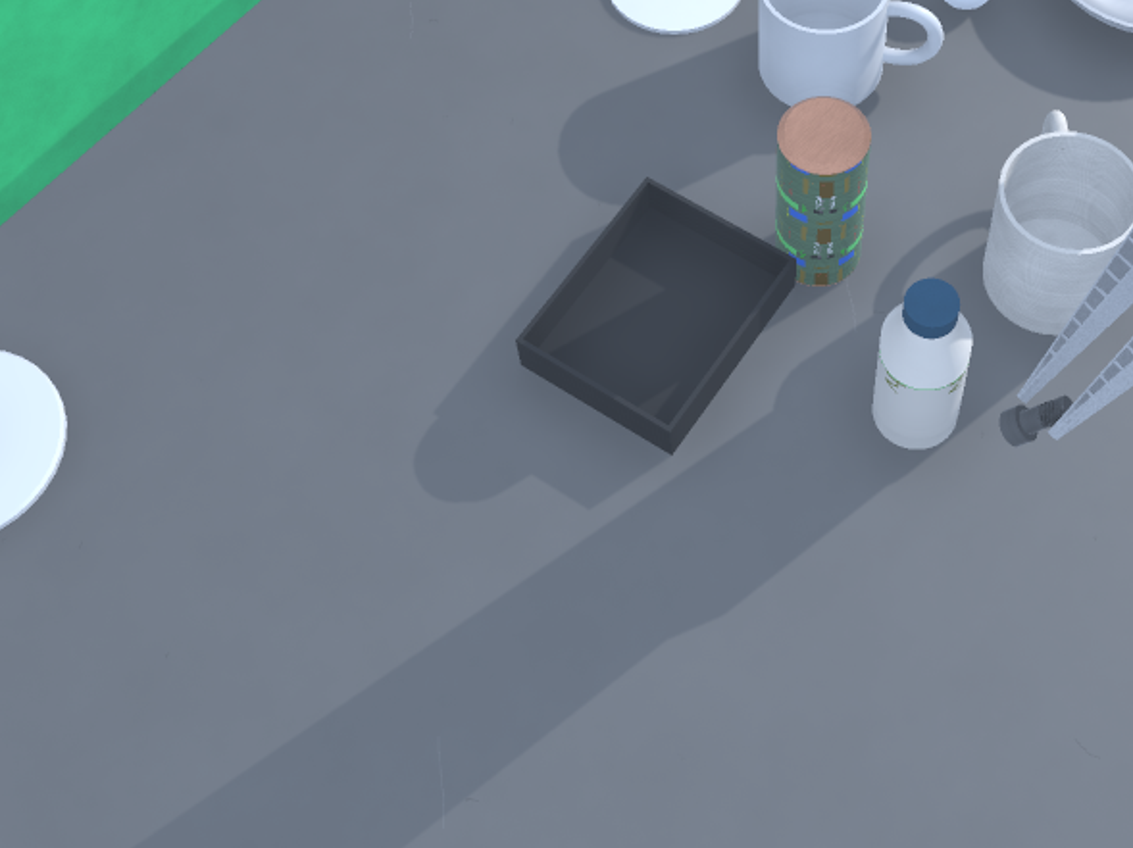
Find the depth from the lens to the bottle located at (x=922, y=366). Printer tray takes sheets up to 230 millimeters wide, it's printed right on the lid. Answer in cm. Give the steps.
Real span ≈ 4.9 cm
Edges: (877, 356), (966, 371)
Apparent span = √((966 − 877)² + (371 − 356)²) = 90 px
Focal length ≈ 1910 px
Distance = focal length × real span ÷ apparent span = 1910 × 4.9 ÷ 90 = 104.0 cm
